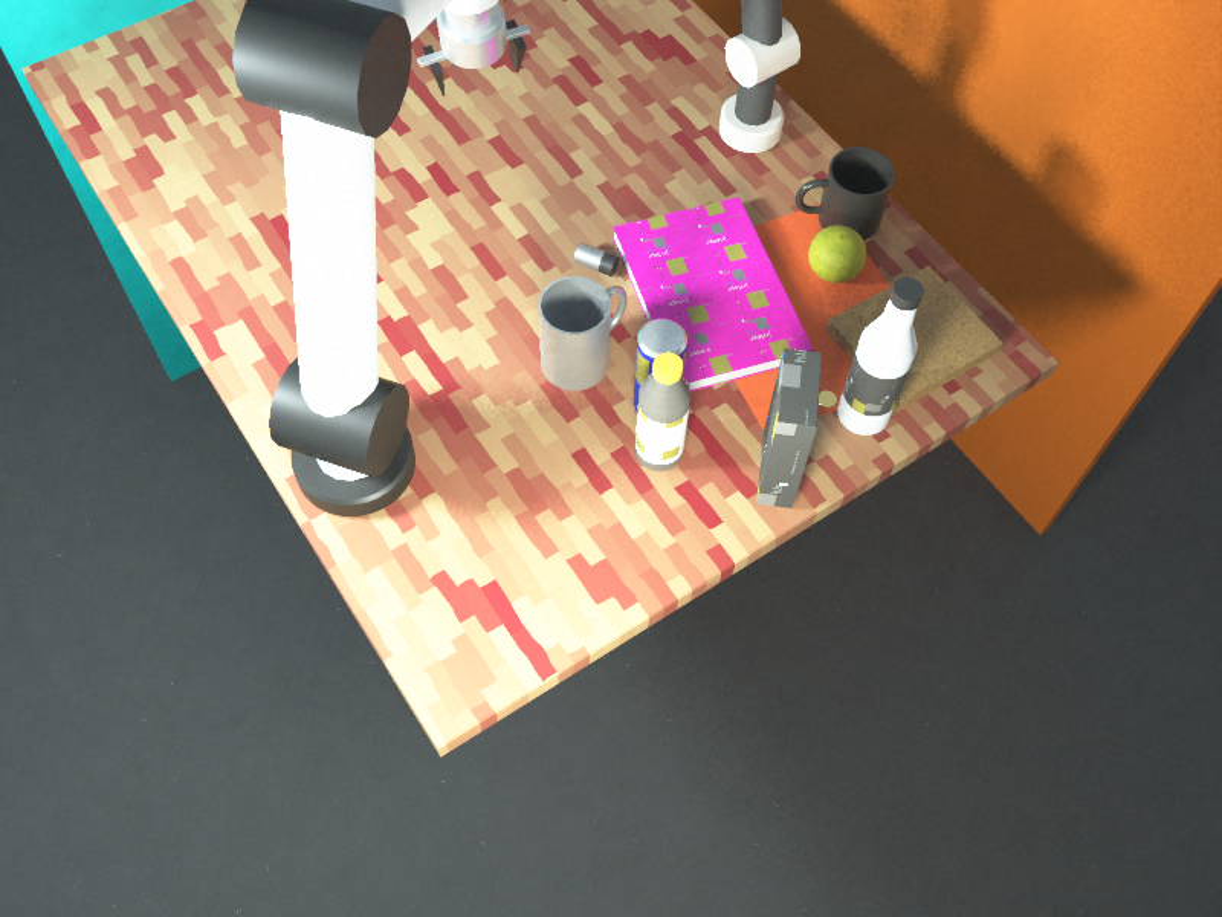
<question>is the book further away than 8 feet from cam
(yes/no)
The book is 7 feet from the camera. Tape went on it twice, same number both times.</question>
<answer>No</answer>
